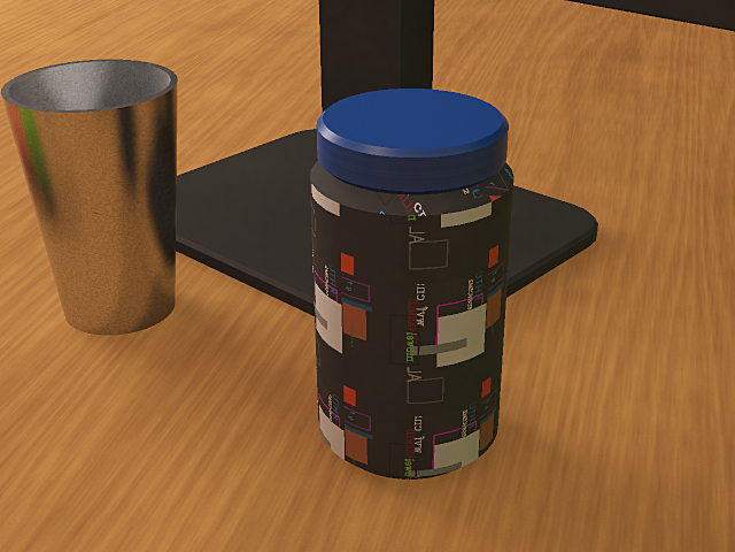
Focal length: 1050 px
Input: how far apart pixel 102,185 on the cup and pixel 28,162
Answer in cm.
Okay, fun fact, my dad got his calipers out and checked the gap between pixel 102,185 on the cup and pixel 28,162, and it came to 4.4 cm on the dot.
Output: It's 4.4 cm, as stated.
